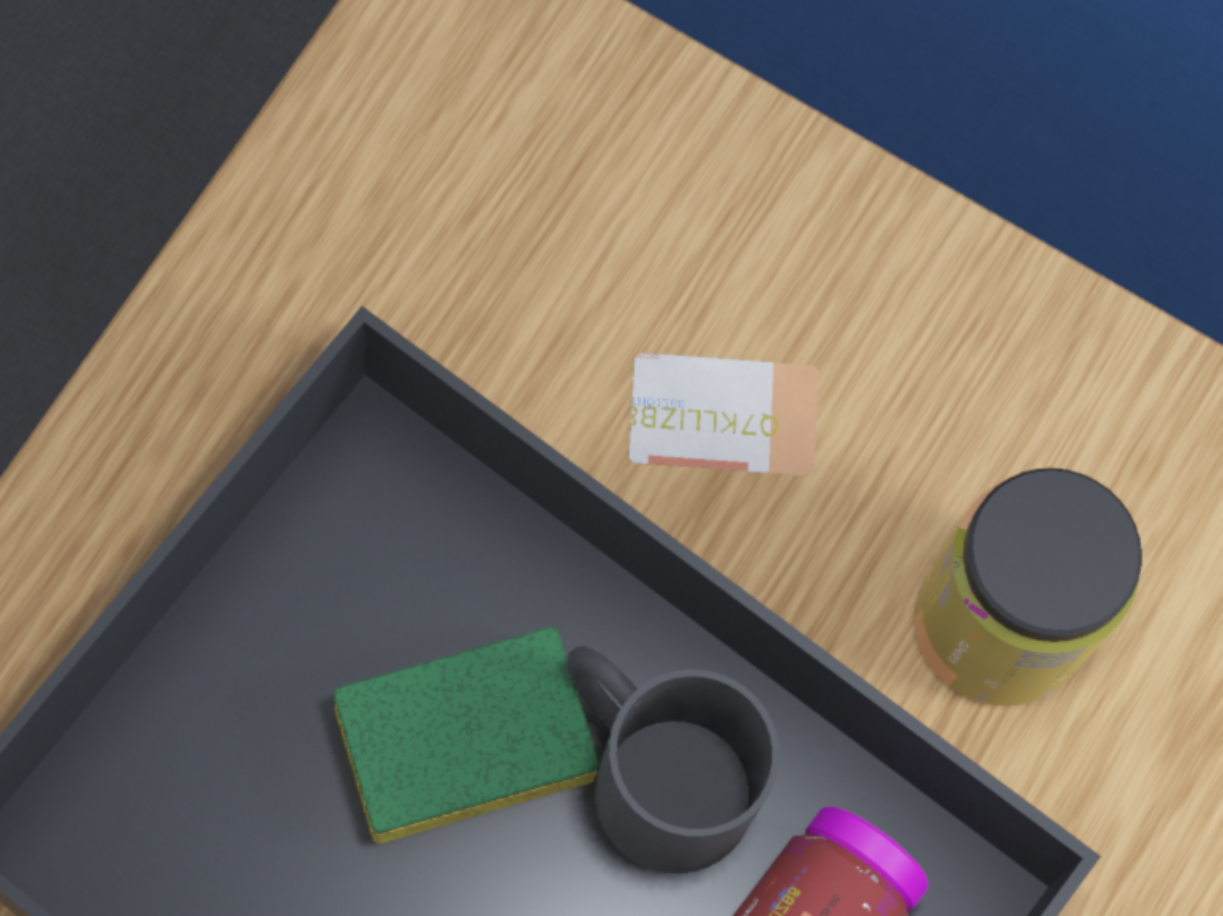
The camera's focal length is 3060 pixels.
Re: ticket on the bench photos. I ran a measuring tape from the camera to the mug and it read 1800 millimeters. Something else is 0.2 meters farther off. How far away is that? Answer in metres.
2 meters
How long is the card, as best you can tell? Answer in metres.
0.11 meters
